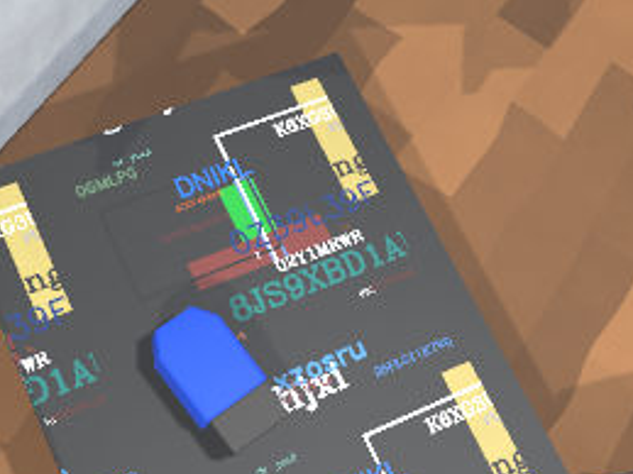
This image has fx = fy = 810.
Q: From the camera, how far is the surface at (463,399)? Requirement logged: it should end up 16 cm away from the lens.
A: 22.2 cm, roughly.
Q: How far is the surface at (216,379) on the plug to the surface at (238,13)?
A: They're about 15 cm apart.
